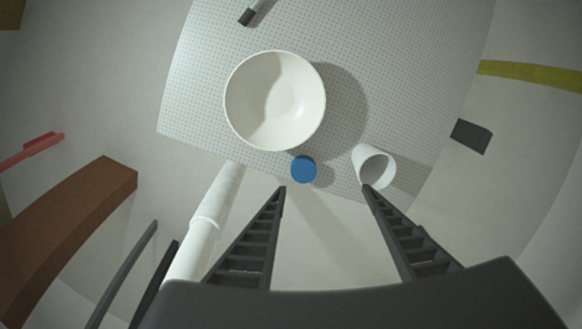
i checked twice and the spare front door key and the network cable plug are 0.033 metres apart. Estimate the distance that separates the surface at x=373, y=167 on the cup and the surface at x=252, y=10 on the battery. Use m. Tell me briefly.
~0.403 metres
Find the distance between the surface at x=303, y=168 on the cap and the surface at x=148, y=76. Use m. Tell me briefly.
Somewhere around 1.38 metres.
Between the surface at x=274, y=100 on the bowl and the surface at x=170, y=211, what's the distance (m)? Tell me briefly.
1.619 metres or so.
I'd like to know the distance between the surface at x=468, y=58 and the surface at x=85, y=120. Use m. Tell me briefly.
Around 2.345 metres, point to point.
